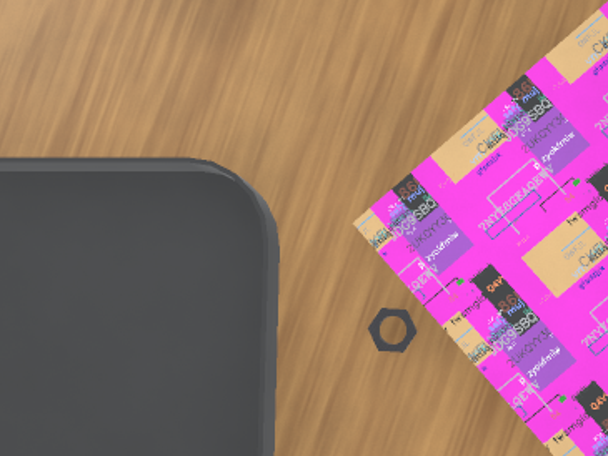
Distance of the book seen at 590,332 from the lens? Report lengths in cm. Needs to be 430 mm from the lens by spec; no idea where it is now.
31.9 centimeters.

